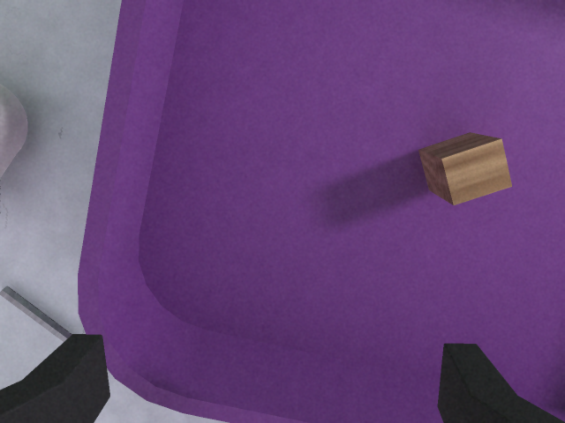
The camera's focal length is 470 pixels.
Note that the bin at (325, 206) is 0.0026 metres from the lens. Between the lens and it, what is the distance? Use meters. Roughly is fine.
It looks closer to 0.21 metres, so I'd double-check that 0.0026 metres.

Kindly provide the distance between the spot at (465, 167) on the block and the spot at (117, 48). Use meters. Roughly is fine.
0.13 metres.

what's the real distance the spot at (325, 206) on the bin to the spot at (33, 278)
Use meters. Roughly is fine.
0.14 metres.

